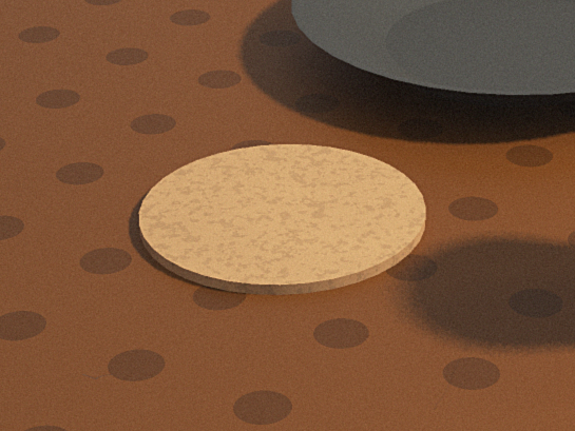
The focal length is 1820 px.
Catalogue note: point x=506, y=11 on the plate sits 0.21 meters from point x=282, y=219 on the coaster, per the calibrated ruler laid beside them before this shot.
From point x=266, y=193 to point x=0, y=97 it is 0.15 meters.
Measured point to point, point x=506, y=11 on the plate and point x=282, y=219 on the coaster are 0.21 meters apart.
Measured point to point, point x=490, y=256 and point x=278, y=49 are 0.2 meters apart.
